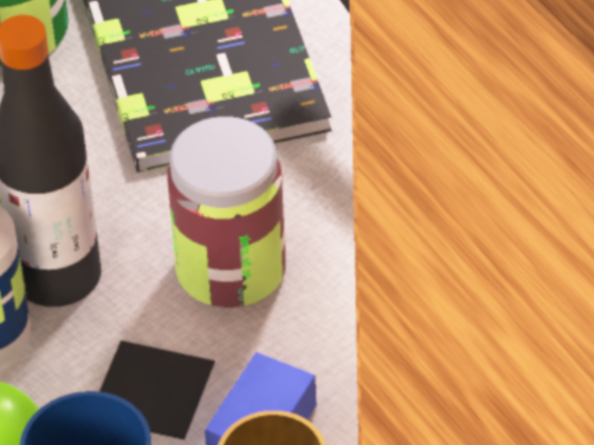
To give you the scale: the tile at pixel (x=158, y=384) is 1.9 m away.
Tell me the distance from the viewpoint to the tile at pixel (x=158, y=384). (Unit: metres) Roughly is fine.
1.9 m
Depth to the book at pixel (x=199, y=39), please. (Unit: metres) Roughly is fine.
2.1 m
